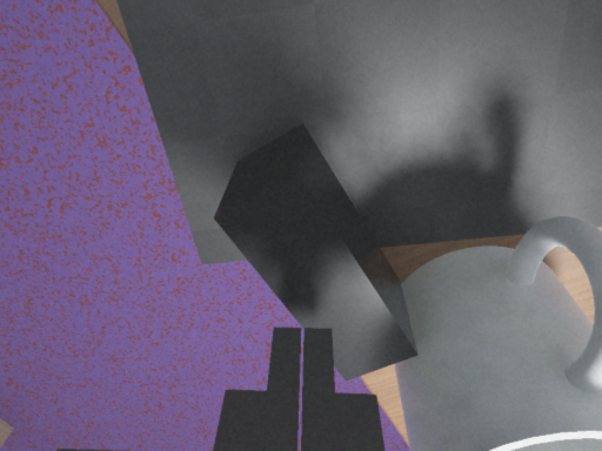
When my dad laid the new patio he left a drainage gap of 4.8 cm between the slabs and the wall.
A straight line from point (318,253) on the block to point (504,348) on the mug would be 6.8 cm long.
